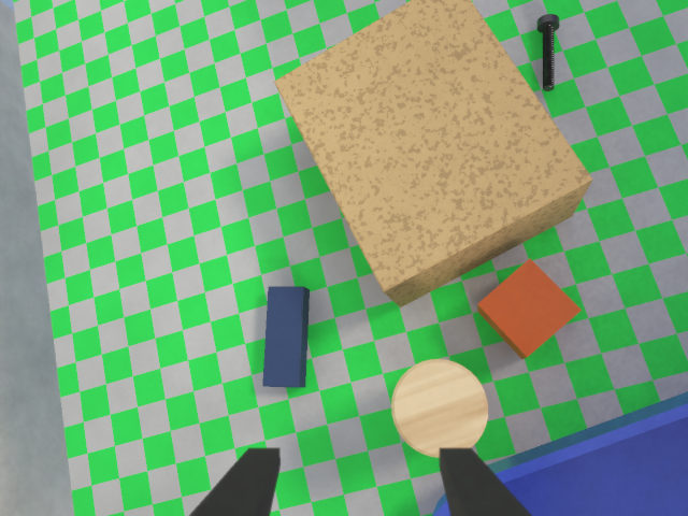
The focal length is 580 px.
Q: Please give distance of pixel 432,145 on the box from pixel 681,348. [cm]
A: Approximately 15.2 centimetres
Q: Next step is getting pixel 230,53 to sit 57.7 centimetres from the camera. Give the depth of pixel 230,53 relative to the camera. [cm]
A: Approximately 36.3 centimetres
